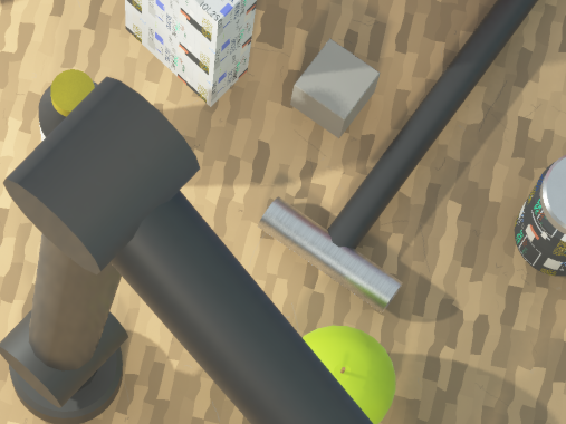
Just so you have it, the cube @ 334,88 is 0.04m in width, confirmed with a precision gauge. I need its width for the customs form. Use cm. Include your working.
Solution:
Physical size = 4.0 cm (as stated)
Answer: 4.0 cm
